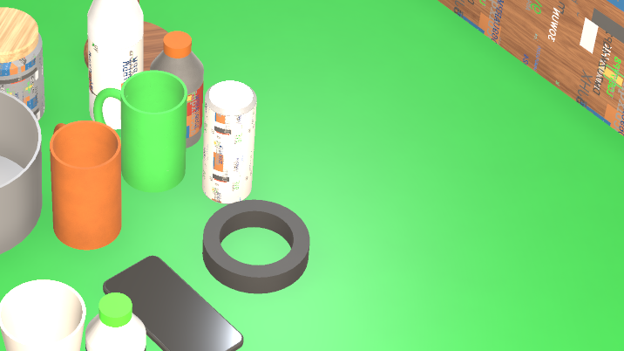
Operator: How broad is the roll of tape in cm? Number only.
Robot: 11
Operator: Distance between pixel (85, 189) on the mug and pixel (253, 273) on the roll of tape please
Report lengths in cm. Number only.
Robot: 19
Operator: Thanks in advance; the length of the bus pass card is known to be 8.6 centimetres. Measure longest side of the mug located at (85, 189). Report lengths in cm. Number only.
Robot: 13
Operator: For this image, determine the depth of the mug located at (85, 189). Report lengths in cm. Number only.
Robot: 174
